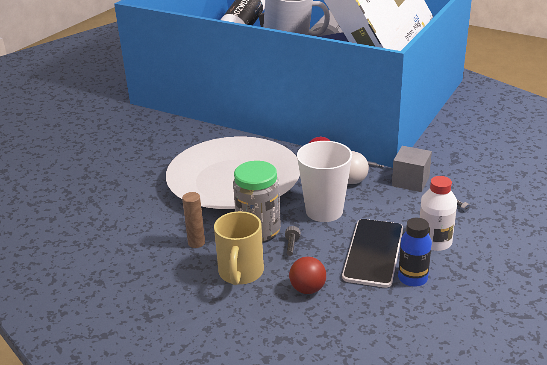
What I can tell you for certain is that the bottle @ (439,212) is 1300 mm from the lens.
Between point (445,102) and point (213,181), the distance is 654 mm.
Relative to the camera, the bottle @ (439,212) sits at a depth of 1300 mm.
